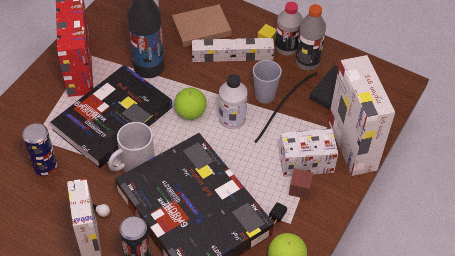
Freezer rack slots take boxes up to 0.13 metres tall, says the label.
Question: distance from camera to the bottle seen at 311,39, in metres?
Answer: 1.84 metres

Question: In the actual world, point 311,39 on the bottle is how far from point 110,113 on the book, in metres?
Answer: 0.5 metres

